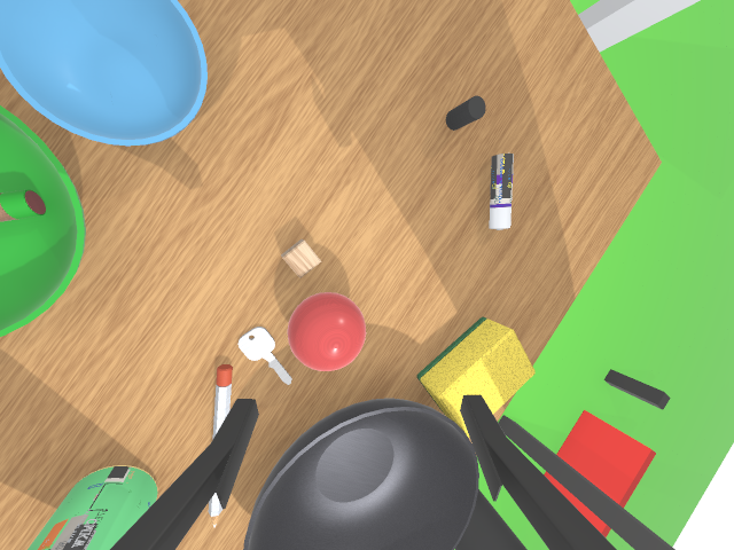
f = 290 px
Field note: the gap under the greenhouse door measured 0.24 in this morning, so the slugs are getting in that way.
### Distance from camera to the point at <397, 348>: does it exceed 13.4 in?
nope

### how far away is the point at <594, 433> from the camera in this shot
70.2 in

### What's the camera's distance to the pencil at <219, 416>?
8.4 in

